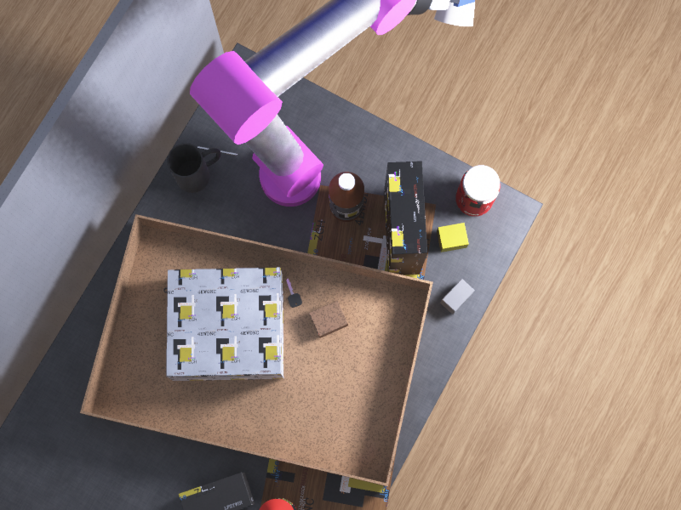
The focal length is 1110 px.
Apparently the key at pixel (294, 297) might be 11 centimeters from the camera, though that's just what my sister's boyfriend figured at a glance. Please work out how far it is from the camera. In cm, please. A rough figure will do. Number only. 222
